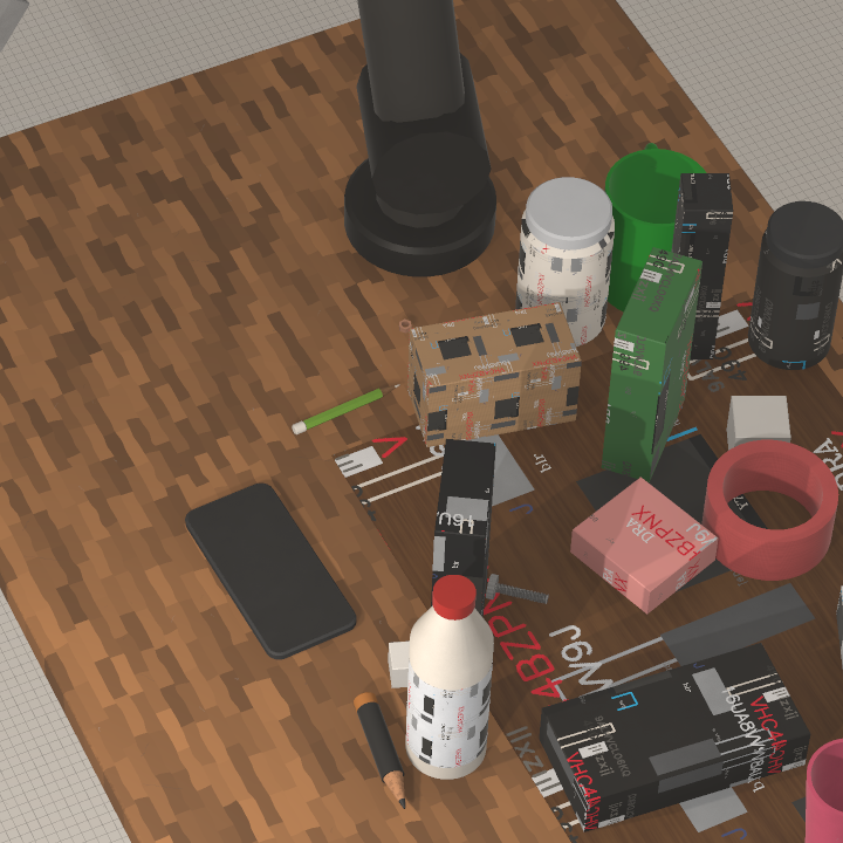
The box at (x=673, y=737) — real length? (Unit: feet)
It's 0.6 feet long.
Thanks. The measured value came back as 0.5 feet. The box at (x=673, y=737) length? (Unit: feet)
The answer is 0.5 feet.
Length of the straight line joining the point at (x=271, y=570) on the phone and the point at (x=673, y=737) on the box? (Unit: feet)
I get 0.9 feet.
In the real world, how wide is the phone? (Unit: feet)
0.2 feet wide.
